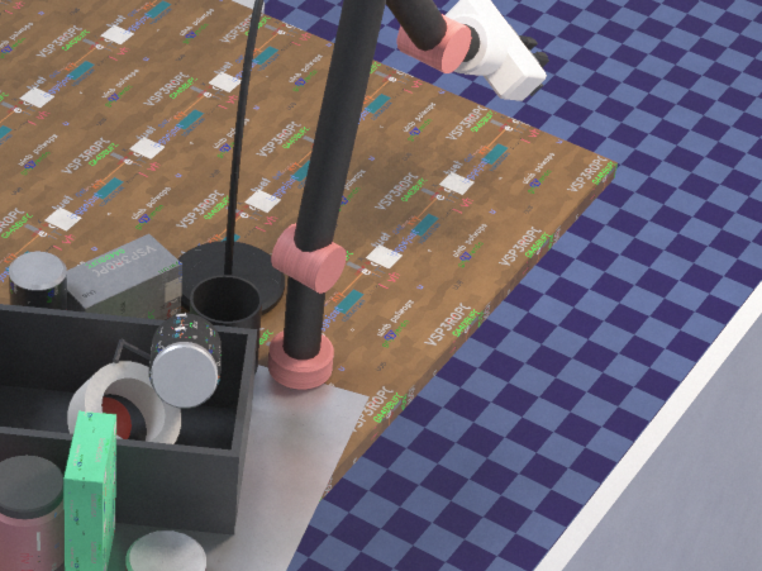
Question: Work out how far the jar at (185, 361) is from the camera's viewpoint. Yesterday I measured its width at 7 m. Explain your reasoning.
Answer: 7 m can't be right, so I'll go by the picture.
Real span ≈ 7.3 cm
Endpoints: (150, 358), (220, 364)
Span in pixels = √((220 − 150)² + (364 − 358)²) = 70 px
Focal length ≈ 2320 px
Distance from the camera = focal length × real span ÷ span in pixels = 2320 × 7.3 ÷ 70 = 241.9 cm
